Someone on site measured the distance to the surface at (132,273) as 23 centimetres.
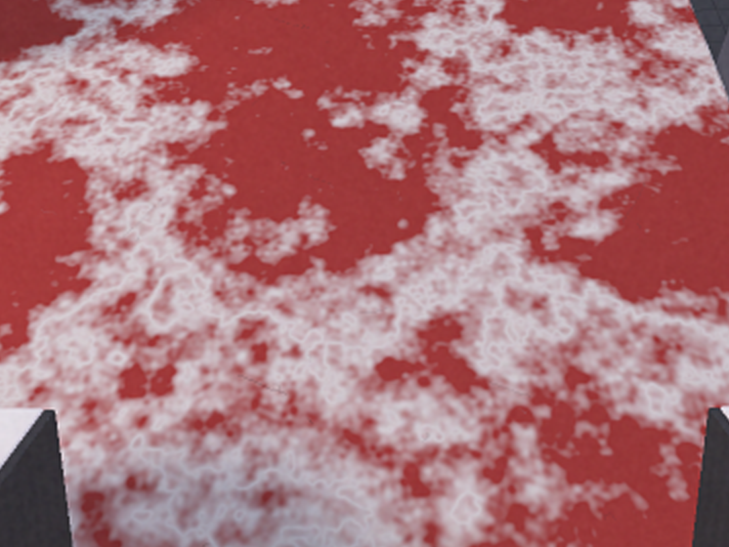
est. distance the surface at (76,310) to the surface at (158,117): 7.3 centimetres
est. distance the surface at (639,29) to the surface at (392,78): 8.7 centimetres
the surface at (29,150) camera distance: 25.9 centimetres
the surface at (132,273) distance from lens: 23 centimetres
